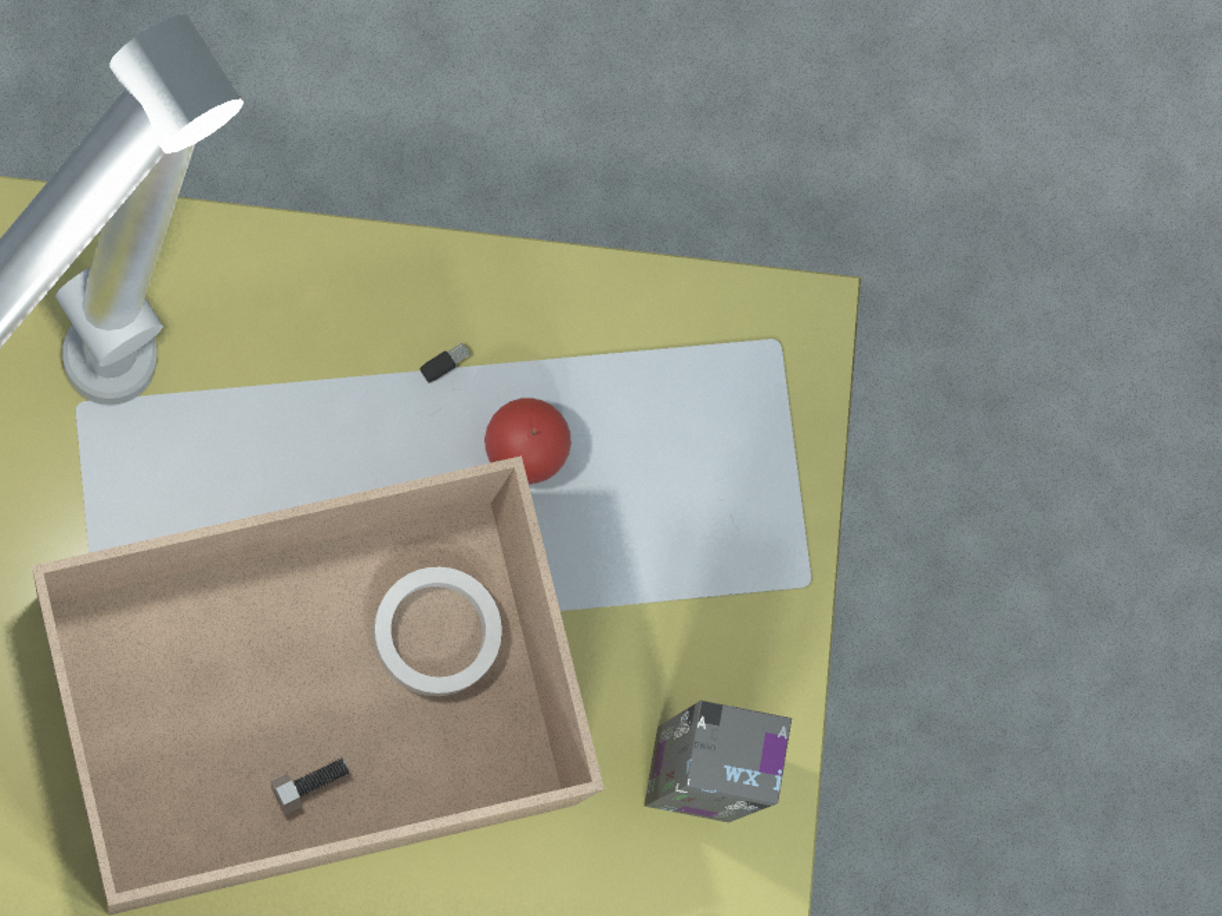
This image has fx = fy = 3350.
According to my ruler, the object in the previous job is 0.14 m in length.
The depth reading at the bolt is 2.65 m.
